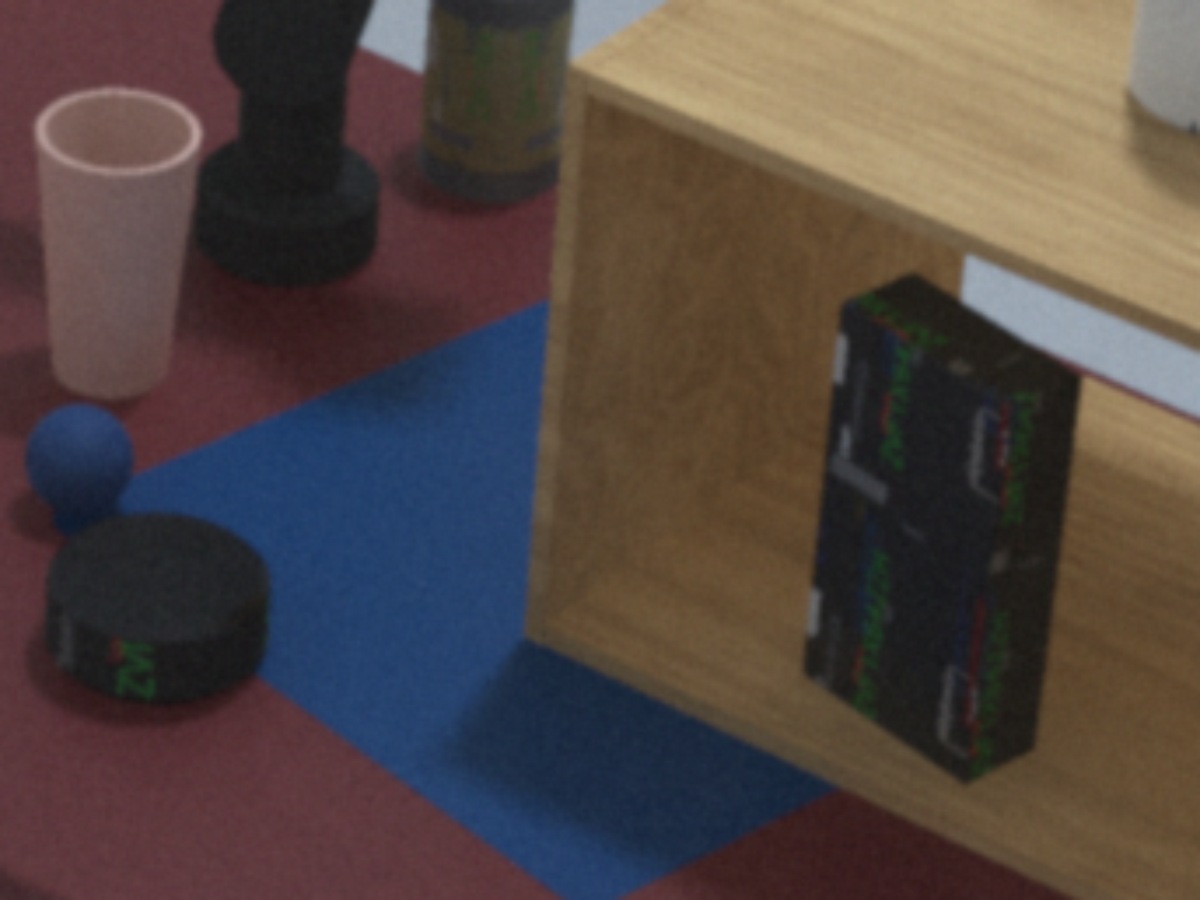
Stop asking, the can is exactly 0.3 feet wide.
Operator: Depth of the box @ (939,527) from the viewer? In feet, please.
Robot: 8.6 feet.
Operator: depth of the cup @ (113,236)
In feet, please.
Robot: 9.3 feet.
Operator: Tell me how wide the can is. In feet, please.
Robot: 0.3 feet.
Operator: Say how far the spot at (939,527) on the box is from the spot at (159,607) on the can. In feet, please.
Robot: 1.1 feet.
